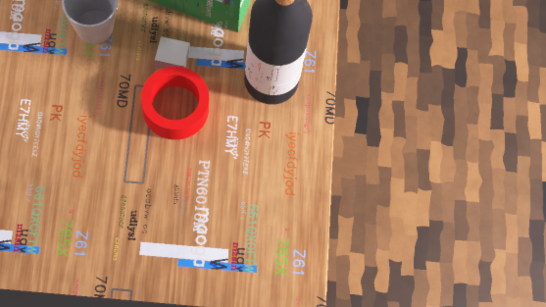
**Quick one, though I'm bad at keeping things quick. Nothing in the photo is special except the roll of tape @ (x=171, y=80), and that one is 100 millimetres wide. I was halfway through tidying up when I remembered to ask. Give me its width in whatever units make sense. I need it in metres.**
0.1 m

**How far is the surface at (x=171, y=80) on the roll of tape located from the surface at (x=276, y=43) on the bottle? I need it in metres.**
~0.25 m

